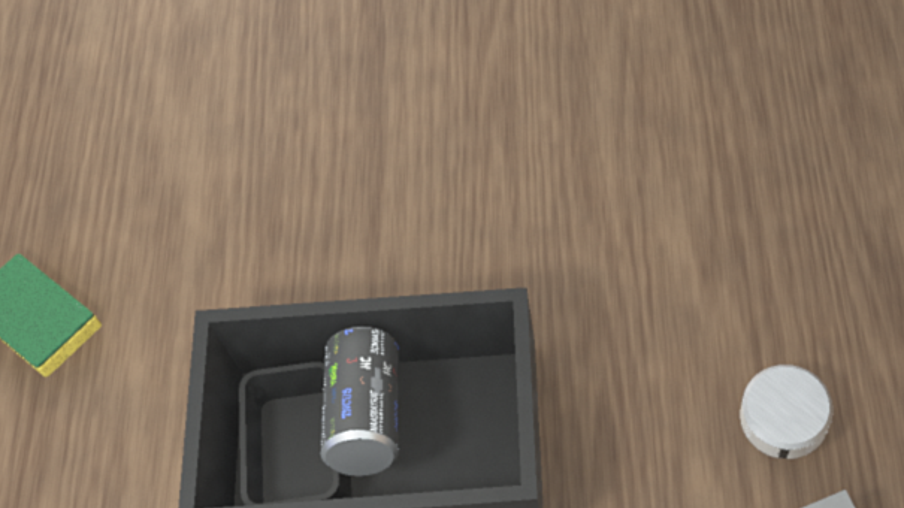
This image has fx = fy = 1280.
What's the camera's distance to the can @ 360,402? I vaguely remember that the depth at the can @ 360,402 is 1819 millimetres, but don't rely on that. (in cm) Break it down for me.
True size ≈ 13.1 cm
Edges: (360, 327), (360, 474)
Size in the image = 474 - 327 = 147 px
Distance = focal length × true size / size in the image = 1280 × 13.1 / 147 = 114.1 cm
